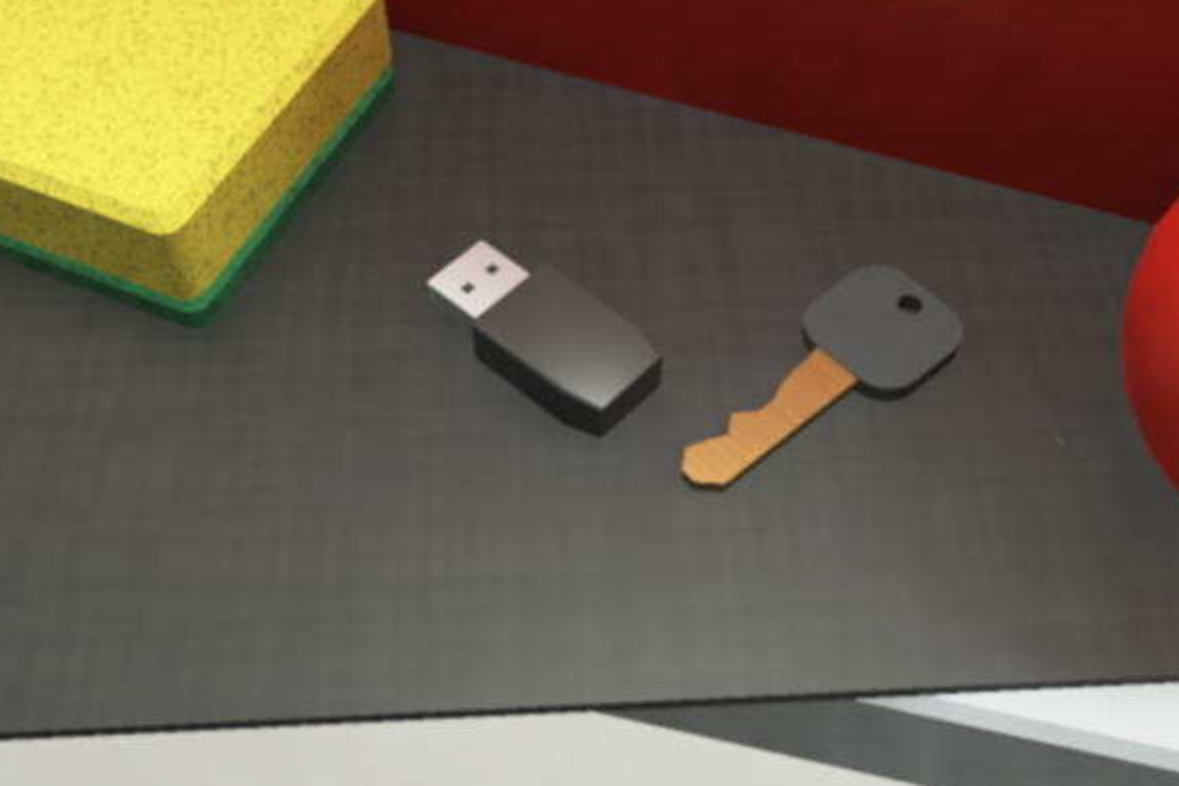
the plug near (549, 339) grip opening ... 18 mm
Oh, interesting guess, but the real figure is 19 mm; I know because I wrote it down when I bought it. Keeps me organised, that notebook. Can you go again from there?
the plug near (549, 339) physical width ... 19 mm
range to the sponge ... 231 mm
